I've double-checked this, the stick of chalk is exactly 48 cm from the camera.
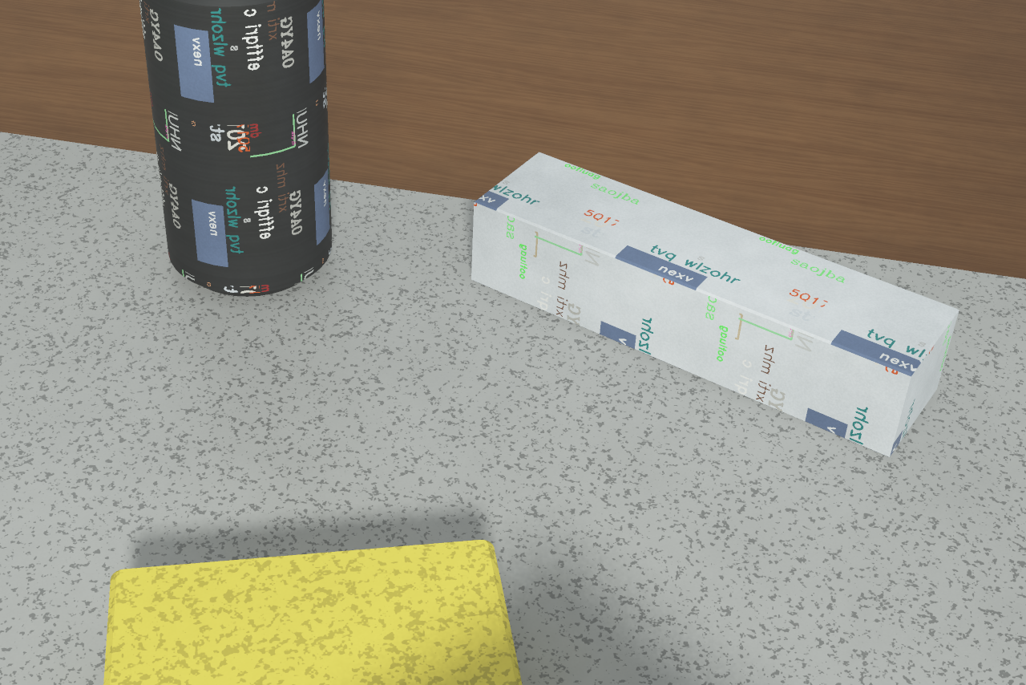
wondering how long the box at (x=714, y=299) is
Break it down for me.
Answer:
Distance ≈ 58.0 cm
Edges: (473, 214), (937, 388)
Apparent span = sqrt((937 - 473)^2 + (388 - 214)^2) = 496 px
Focal length ≈ 1520 px
True span = distance * apparent span / focal length = 58.0 * 496 / 1520 = 18.9 cm
